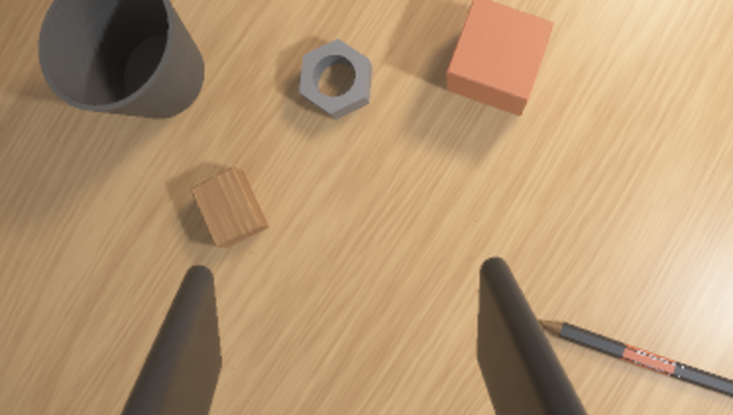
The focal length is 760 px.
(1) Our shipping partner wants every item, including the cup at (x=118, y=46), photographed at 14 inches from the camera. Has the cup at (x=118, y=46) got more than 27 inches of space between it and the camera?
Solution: Nope.
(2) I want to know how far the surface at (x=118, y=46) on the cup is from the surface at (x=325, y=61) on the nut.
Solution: Roughly 5 inches.
